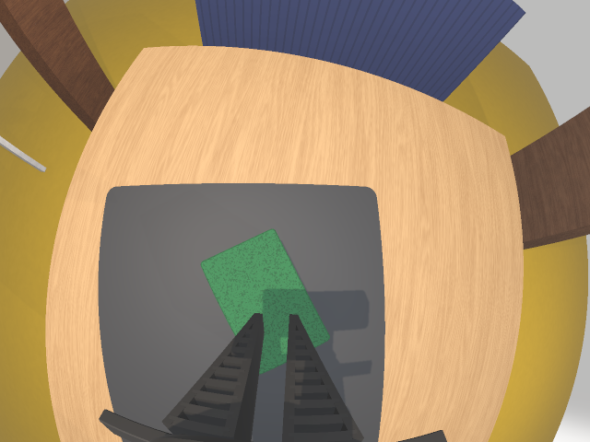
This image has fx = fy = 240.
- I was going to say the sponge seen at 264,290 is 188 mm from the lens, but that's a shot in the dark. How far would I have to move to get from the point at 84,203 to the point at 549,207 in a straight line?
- 1912 mm
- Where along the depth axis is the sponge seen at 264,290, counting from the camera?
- 162 mm
